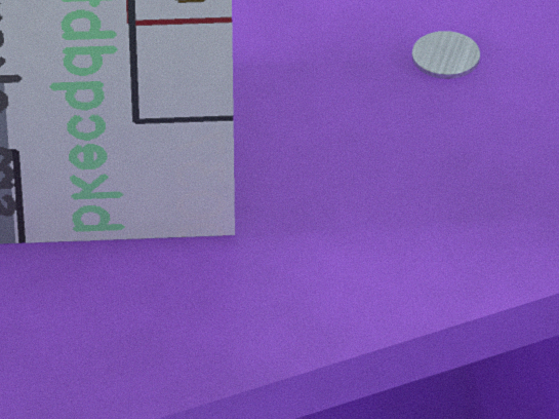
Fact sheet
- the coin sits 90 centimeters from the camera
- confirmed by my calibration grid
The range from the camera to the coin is 90 centimeters.
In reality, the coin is 1.9 centimeters wide.
